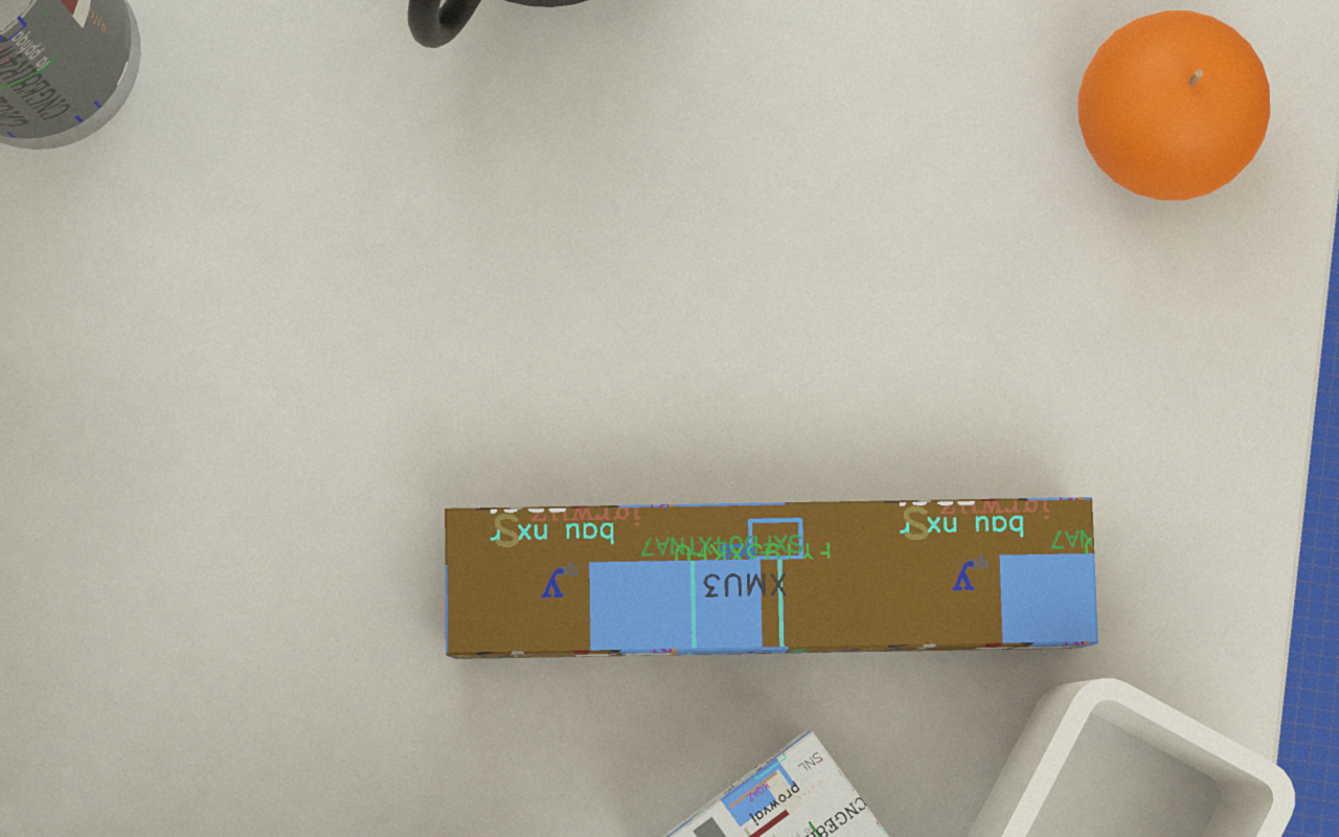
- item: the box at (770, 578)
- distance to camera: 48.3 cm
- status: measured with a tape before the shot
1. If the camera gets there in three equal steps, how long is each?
16.1 cm.
